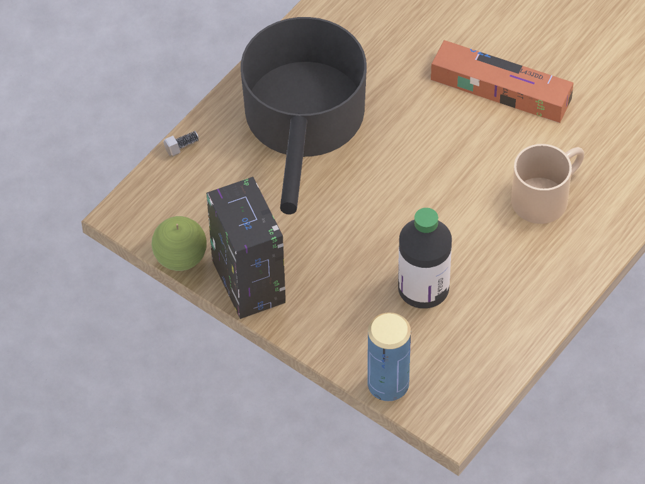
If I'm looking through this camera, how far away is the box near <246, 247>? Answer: It's roughly 3.15 meters from the lens.
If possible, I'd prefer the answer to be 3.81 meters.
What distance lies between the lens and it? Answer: Somewhere near 3.15 meters.
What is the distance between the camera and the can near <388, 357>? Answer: It's about 3.11 meters away.
